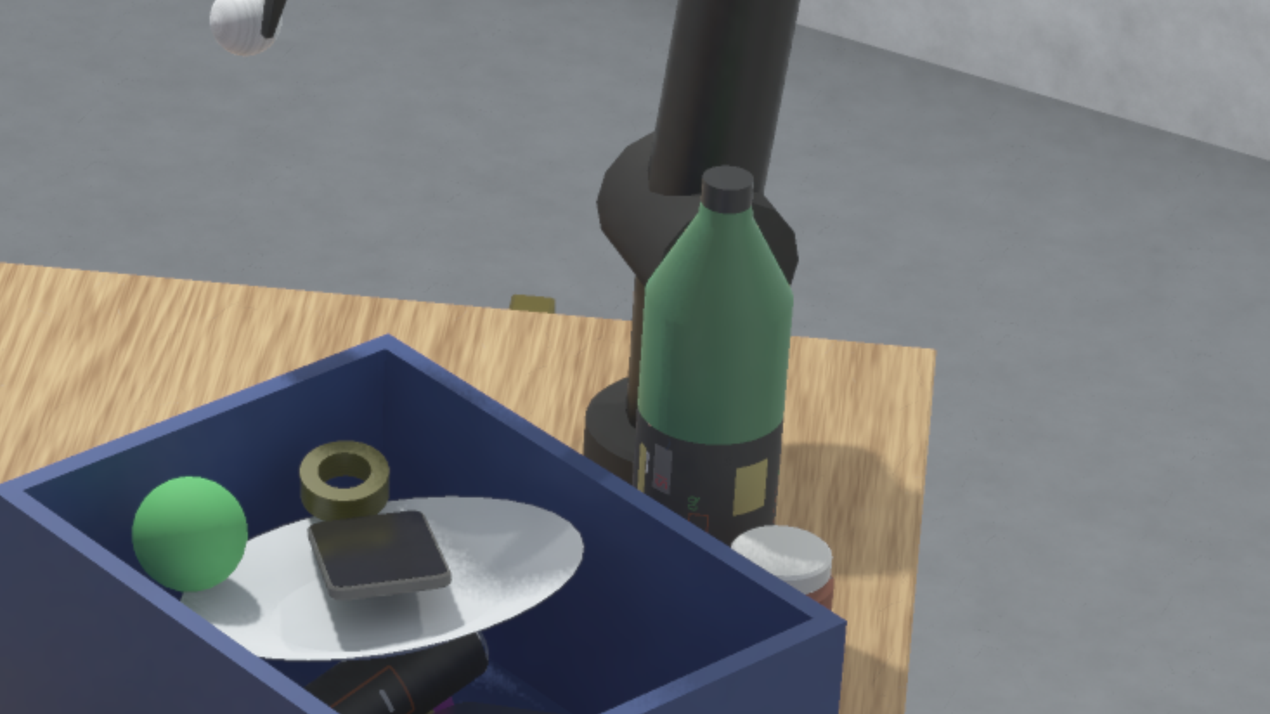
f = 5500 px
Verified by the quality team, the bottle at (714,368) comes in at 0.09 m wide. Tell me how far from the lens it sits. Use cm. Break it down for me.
Real span = 9.0 cm (as stated)
Endpoints: (642, 349), (787, 361)
Span in pixels = √((787 − 642)² + (361 − 349)²) = 145 px
Distance = focal length × real span ÷ span in pixels = 5500 × 9.0 ÷ 145 = 341.4 cm
